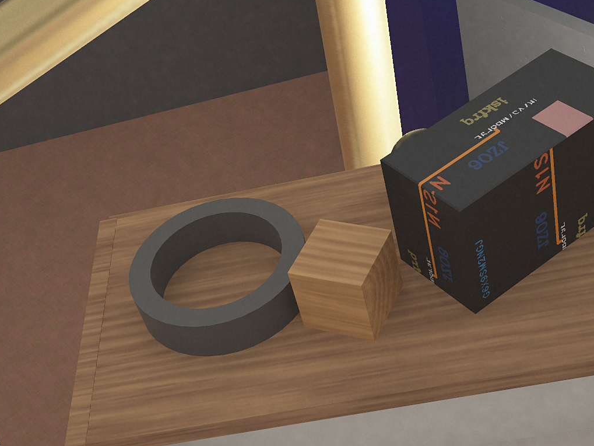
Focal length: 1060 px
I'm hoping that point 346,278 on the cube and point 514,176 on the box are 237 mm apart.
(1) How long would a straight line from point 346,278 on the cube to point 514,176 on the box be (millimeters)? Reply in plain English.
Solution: Roughly 96 mm.
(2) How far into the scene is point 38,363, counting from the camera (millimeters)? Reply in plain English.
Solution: Approximately 2564 mm.
